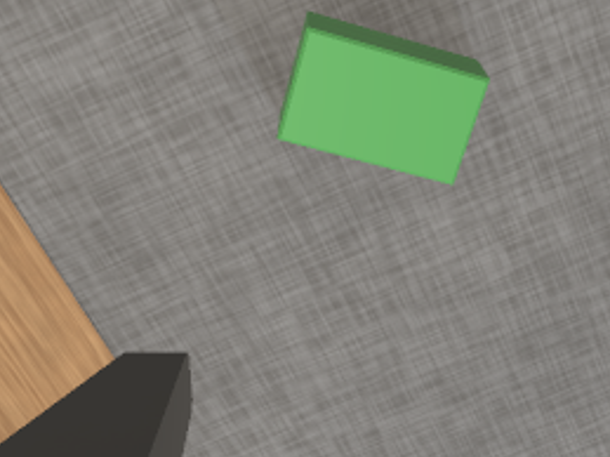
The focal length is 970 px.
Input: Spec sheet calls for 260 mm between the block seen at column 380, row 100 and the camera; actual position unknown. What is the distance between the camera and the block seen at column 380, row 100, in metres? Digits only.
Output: 0.287
